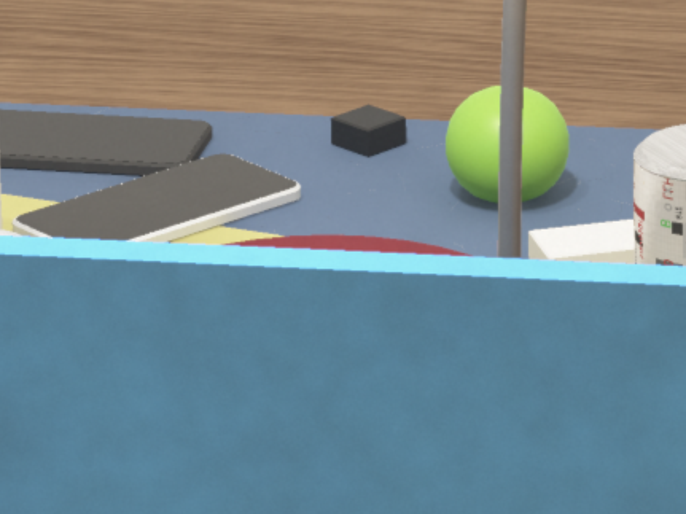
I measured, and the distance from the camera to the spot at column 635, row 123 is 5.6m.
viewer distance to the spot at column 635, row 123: 5.6m
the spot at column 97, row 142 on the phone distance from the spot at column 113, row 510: 0.82m
